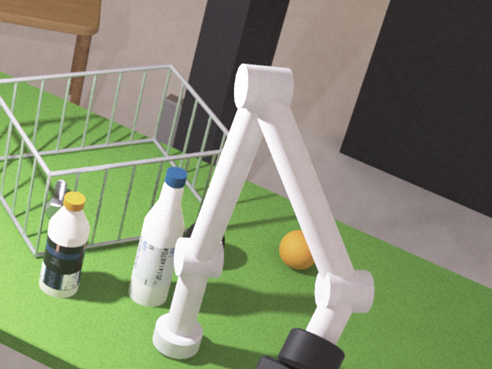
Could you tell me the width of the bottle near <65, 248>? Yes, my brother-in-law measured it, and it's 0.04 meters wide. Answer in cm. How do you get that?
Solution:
Physical span ≈ 4.0 cm (as stated)
So the width is 4.0 cm.
